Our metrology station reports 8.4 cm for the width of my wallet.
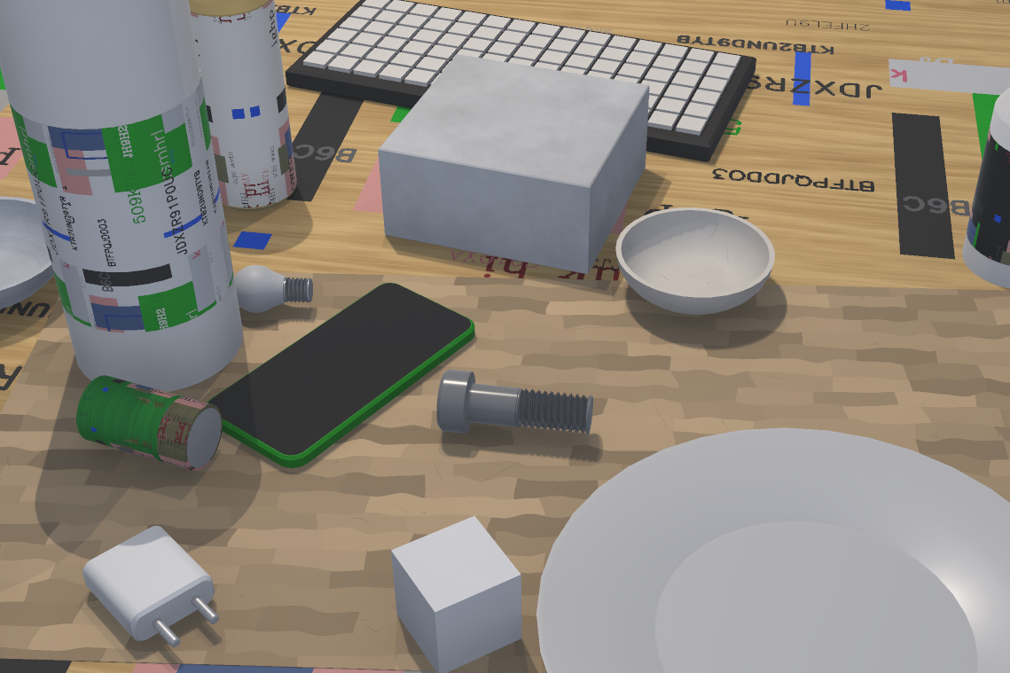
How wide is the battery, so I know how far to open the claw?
3.3 cm
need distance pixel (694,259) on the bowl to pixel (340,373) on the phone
22.1 cm
